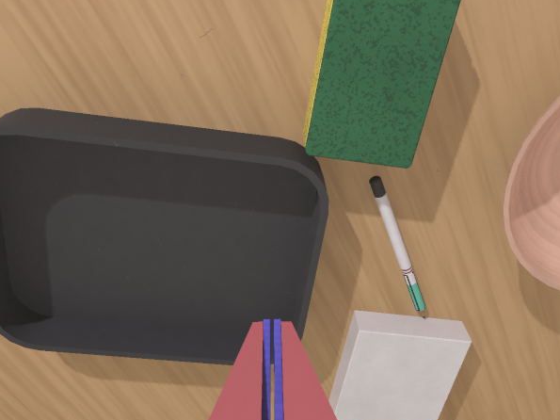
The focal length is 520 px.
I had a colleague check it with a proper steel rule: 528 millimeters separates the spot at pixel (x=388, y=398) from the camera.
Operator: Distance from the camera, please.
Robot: 528 millimeters
